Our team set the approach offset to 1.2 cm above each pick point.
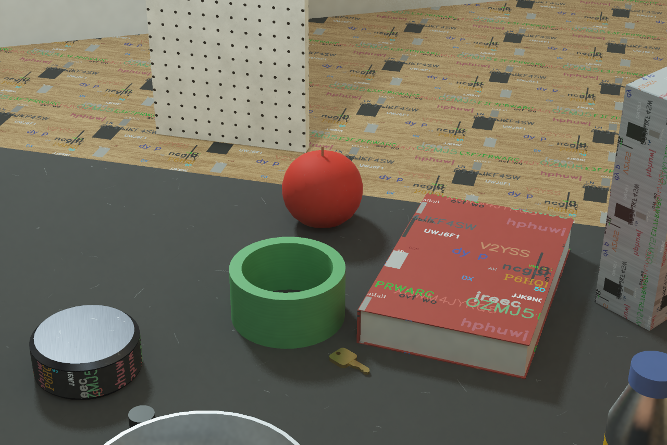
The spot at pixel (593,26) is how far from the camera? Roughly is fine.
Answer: Somewhere near 404 cm.
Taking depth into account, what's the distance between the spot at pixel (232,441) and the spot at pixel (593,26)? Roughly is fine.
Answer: Around 348 cm.
